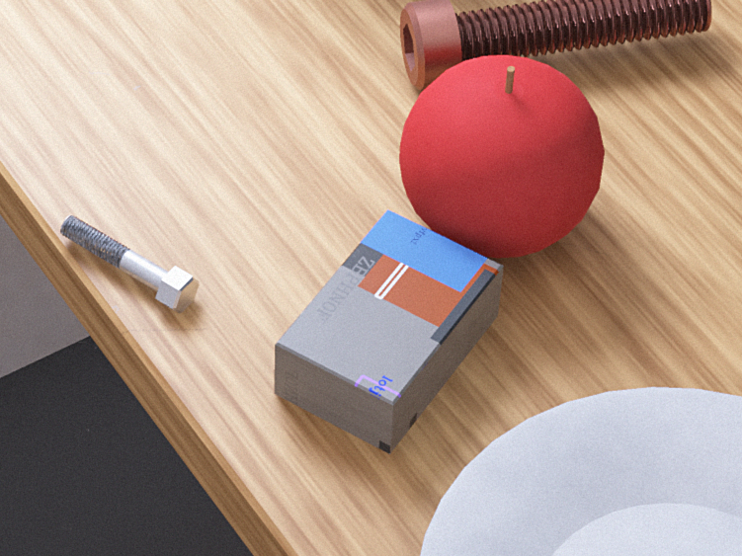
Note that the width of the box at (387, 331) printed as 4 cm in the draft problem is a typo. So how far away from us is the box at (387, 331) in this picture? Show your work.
True size ≈ 5.0 cm
Opposite edges: (327, 282), (448, 376)
Size in the image = √((448 − 327)² + (376 − 282)²) = 153 px
Focal length ≈ 2690 px
Distance = focal length × true size / size in the image = 2690 × 5.0 / 153 = 87.9 cm
